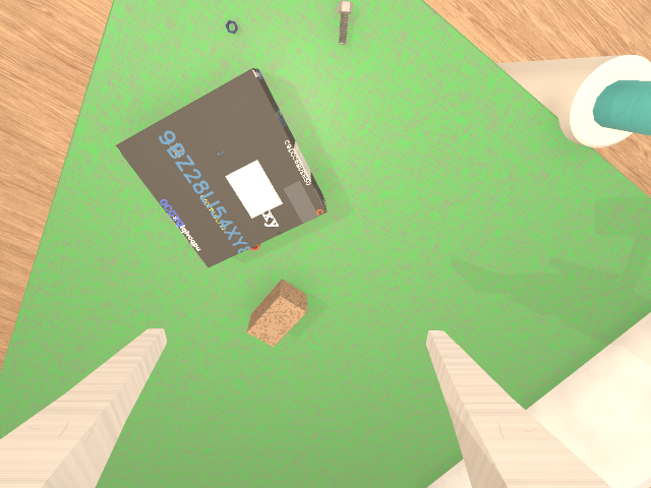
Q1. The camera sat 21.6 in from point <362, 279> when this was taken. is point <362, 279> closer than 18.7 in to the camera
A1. Nope

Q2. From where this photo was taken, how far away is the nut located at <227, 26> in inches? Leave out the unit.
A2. 14.9

